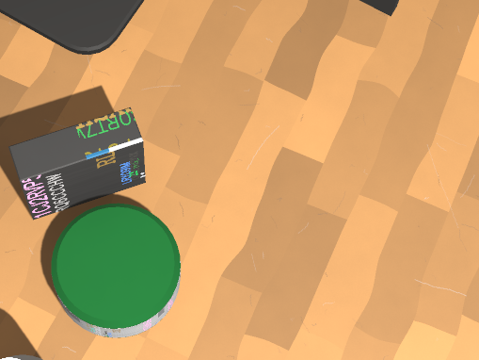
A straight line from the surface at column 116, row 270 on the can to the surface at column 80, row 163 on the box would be 0.074 meters long.
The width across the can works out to 0.083 meters.
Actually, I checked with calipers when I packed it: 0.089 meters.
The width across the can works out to 0.089 meters.
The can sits 0.784 meters from the camera.
